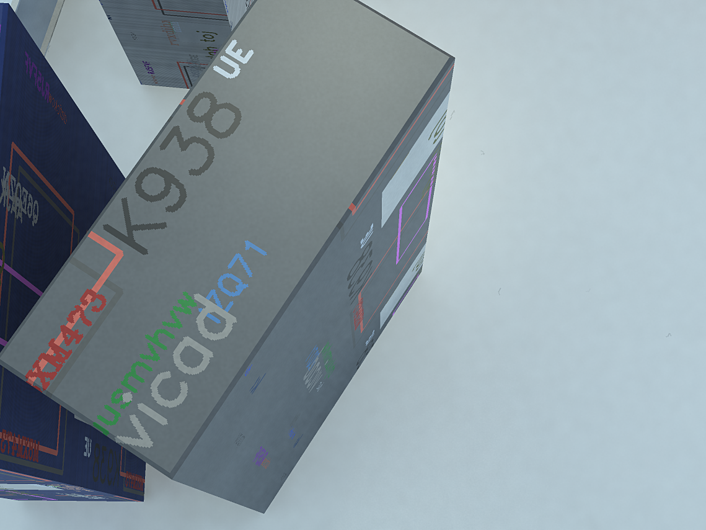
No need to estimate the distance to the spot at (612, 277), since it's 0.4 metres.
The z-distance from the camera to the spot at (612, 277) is 0.4 metres.
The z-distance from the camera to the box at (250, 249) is 0.22 metres.
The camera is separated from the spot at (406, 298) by 0.4 metres.
